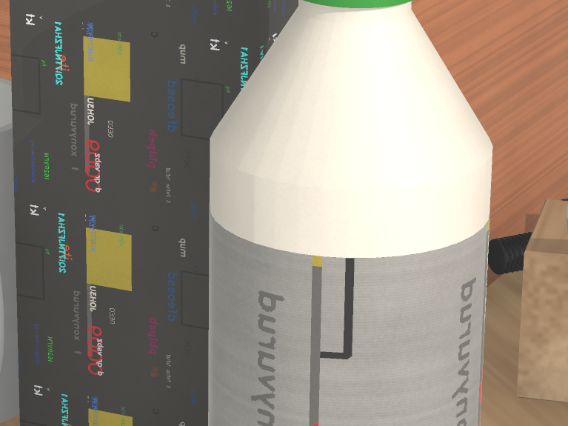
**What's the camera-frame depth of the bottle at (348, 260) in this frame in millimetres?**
Roughly 560 millimeters.

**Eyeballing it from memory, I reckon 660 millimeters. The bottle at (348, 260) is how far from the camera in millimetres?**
Roughly 560 millimeters.

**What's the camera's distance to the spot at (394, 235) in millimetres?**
Roughly 560 millimeters.

